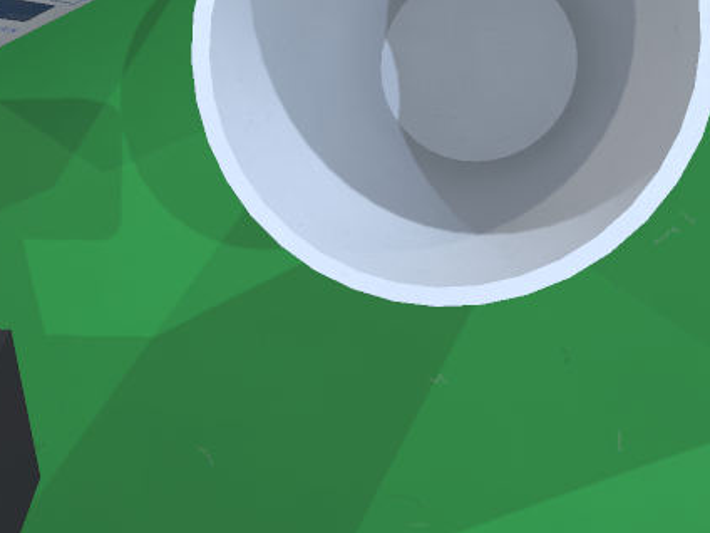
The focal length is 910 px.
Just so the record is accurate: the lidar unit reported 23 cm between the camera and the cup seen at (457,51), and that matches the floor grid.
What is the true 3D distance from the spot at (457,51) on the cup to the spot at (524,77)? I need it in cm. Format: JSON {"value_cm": 1.8}
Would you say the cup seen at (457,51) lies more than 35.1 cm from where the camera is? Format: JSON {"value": false}
